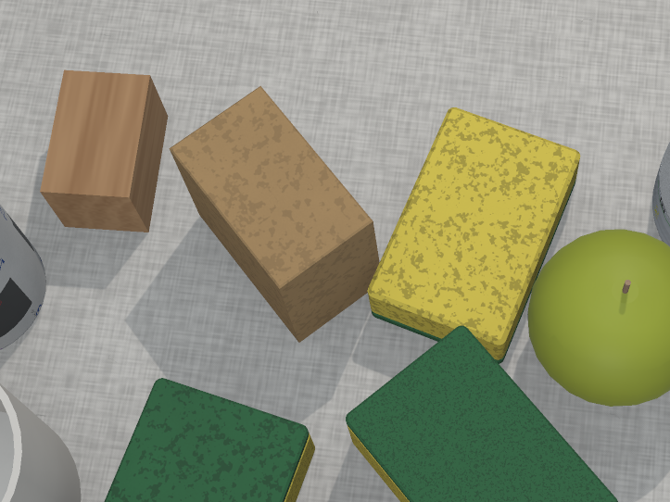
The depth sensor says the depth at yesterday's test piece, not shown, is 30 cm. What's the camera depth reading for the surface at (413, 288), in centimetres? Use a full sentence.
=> The z-distance from the camera to the surface at (413, 288) is 62.4 cm.
